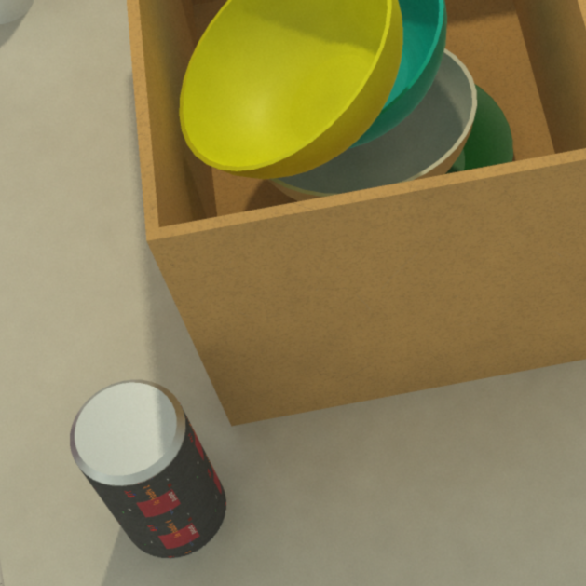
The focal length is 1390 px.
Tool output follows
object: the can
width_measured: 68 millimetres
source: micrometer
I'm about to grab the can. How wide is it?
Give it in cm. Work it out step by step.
True span = 6.8 cm (as stated)
So the width is 6.8 cm.
